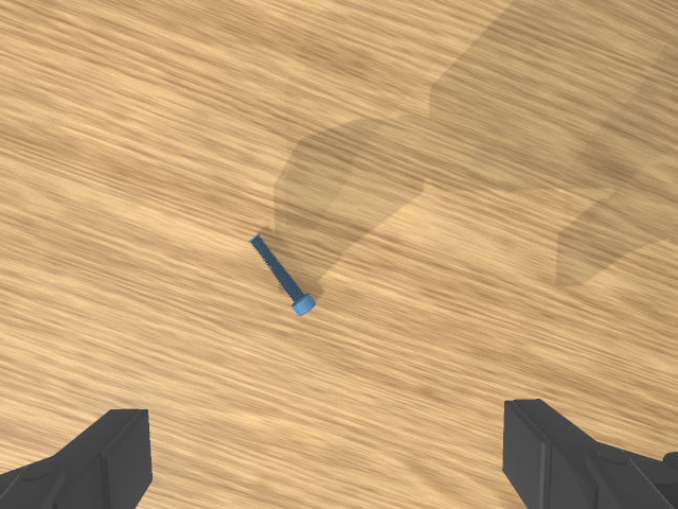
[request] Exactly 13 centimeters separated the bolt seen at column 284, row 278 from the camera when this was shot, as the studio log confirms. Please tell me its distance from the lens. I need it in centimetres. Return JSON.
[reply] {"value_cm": 13}
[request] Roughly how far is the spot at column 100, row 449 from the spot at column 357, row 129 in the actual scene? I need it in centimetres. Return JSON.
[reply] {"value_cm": 9.8}
